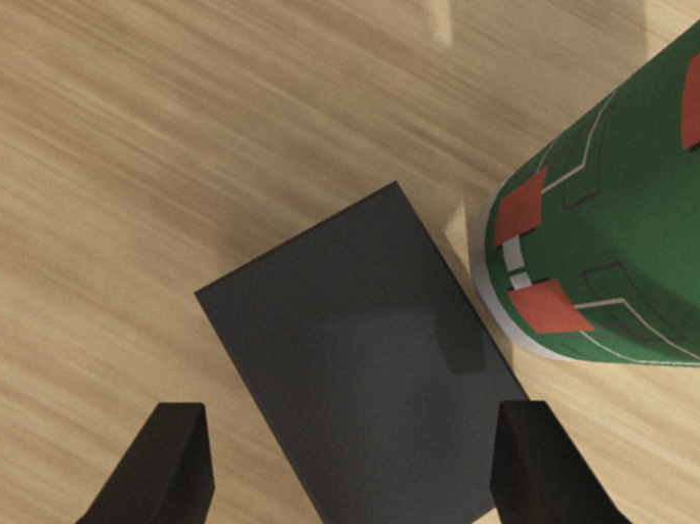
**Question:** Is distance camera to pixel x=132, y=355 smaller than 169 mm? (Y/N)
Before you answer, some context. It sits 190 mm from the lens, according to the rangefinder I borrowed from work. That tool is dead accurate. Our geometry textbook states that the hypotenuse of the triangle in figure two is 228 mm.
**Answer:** N

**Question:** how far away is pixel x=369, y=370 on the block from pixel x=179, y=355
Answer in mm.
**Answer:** 72 mm

